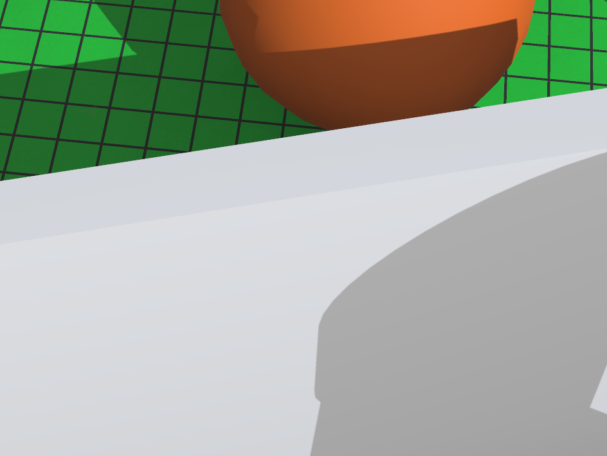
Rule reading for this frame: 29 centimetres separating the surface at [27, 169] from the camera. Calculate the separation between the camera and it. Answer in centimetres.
29 centimetres
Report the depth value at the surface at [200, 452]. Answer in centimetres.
19.9 centimetres
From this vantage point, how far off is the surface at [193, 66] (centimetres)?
30.5 centimetres
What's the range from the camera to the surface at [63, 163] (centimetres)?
29.1 centimetres
